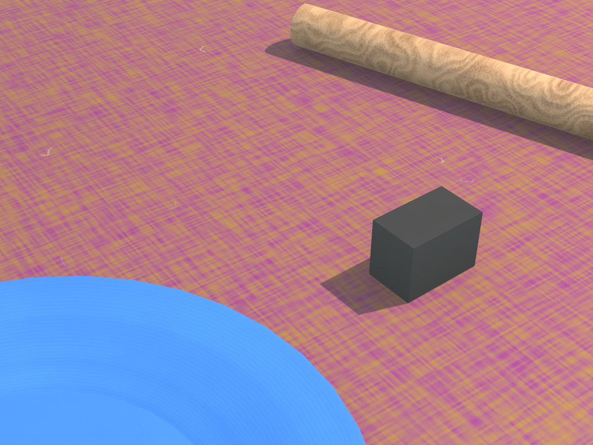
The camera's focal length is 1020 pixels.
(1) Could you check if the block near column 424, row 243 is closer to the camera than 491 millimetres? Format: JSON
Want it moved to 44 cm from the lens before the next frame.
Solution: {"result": true}
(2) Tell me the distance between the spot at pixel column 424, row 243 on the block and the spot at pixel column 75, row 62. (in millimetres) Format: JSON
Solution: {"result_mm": 269}
